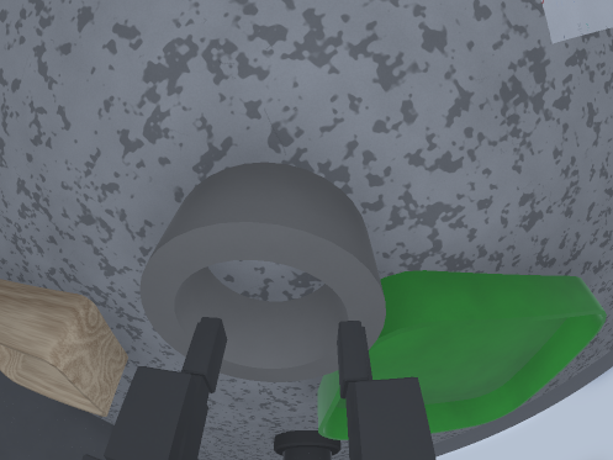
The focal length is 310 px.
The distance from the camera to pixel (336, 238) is 10.7 cm.
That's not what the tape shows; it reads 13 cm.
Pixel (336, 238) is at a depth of 13 cm.
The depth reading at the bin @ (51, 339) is 19.1 cm.
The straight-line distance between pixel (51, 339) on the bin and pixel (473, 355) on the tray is 40.6 cm.
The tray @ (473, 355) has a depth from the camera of 28.6 cm.
